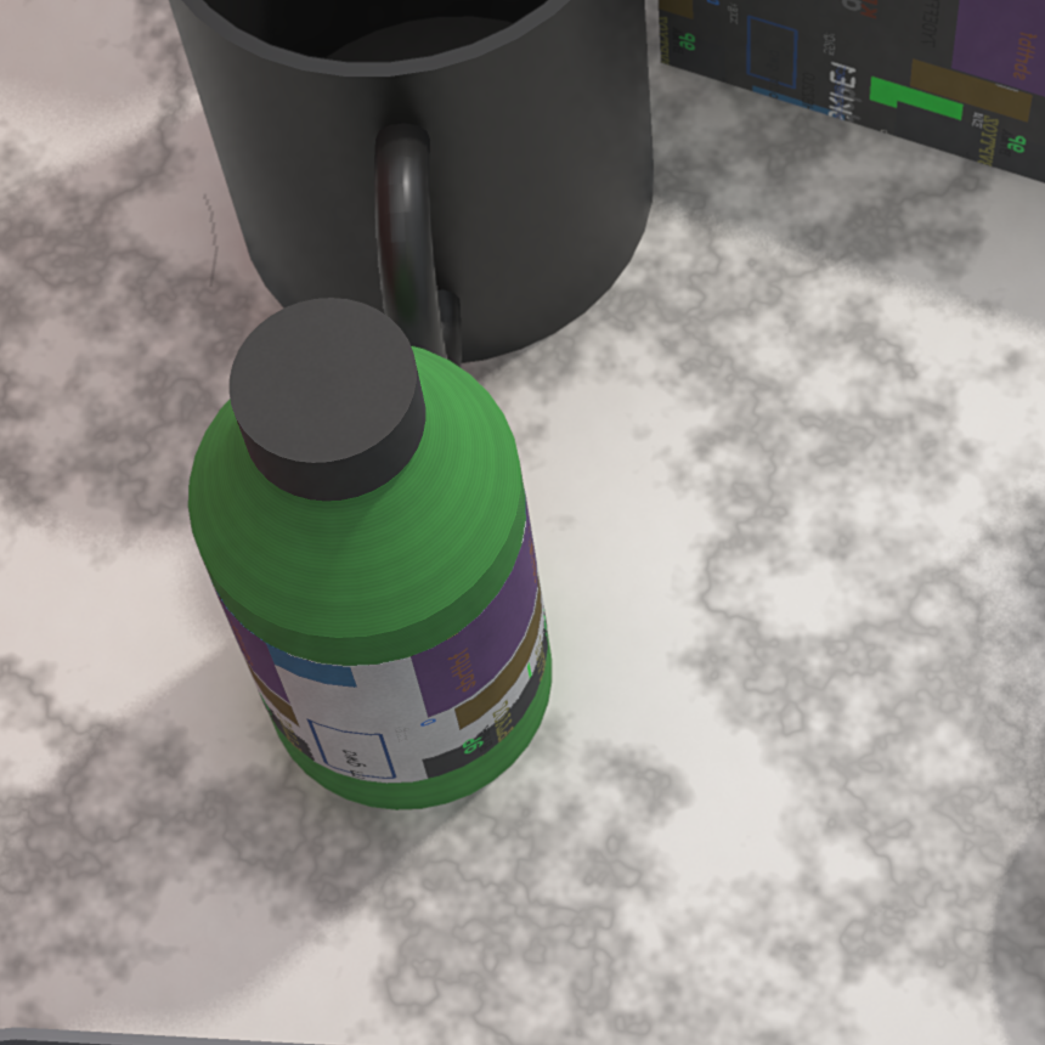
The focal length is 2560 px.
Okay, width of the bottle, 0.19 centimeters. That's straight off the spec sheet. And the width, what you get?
0.19 centimeters can't be right. It looks like about 5.6 centimeters.
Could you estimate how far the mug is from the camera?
46.5 centimeters.
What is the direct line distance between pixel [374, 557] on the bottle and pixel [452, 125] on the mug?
9.3 centimeters.
